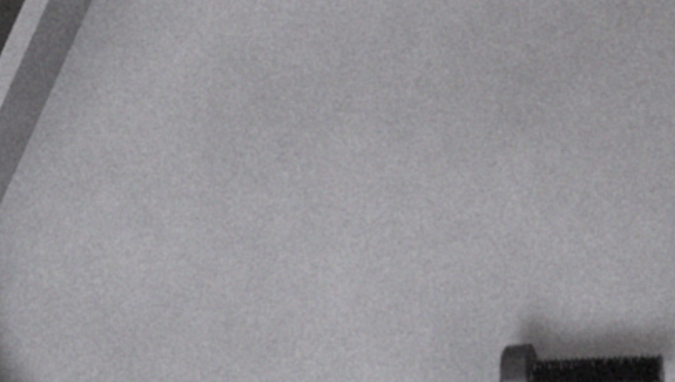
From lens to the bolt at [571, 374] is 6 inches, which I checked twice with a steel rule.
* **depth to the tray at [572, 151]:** 6 inches
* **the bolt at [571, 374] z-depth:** 6 inches
